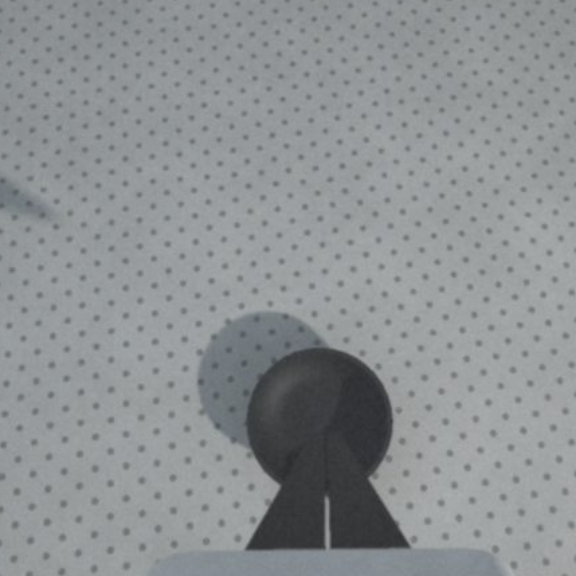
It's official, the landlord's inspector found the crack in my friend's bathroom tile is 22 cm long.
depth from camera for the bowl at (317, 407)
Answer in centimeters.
27.6
